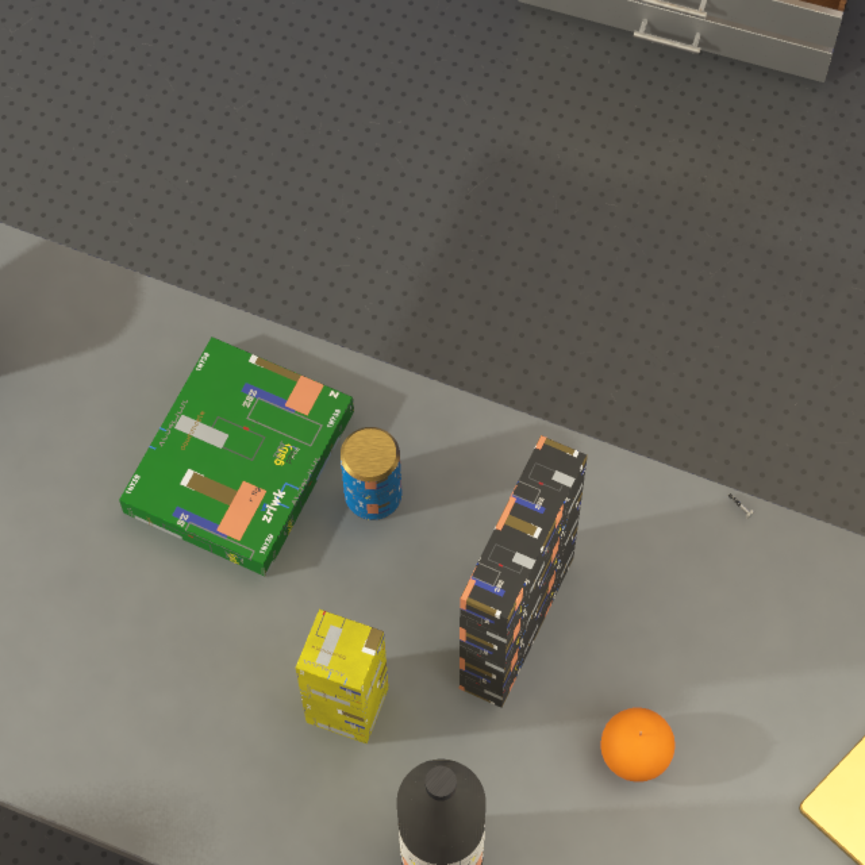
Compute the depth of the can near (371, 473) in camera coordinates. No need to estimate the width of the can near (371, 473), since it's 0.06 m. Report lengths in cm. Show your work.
Actual span ≈ 6.0 cm (given)
Edges: (342, 473), (400, 473)
Apparent span = 400 − 342 = 58 px
Focal length ≈ 2300 px
Depth = focal length × actual span / apparent span = 2300 × 6.0 / 58 = 237.9 cm
